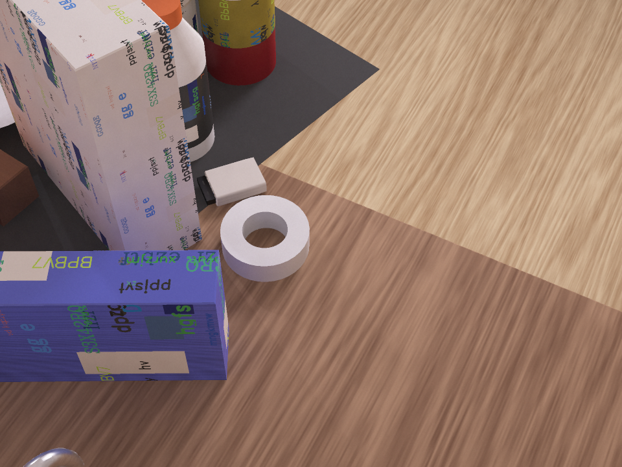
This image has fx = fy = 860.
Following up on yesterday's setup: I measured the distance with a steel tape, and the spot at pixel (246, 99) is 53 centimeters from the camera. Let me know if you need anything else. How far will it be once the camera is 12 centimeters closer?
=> 41 centimeters
